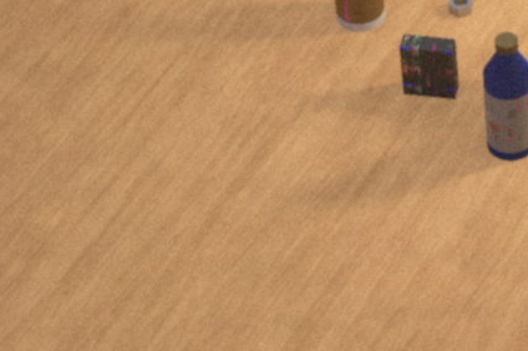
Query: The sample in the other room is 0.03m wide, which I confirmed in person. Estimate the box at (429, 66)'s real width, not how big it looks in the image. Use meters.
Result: 0.08m
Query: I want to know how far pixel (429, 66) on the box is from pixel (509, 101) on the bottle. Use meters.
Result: 0.17m
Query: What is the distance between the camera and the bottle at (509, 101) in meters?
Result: 3m
